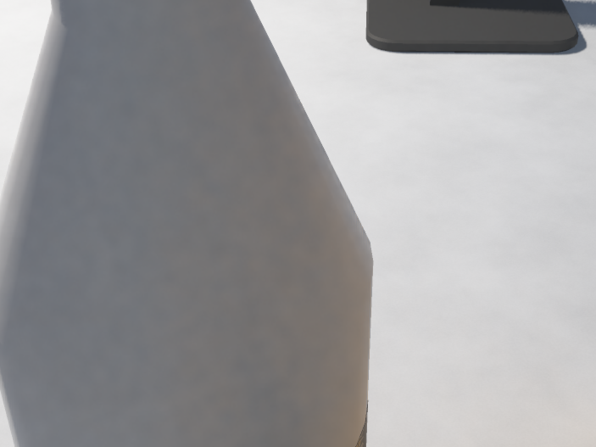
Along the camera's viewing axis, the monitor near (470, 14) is 78 cm out.
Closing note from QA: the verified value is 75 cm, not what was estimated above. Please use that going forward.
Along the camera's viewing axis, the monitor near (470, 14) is 75 cm out.
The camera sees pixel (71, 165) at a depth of 14 cm.
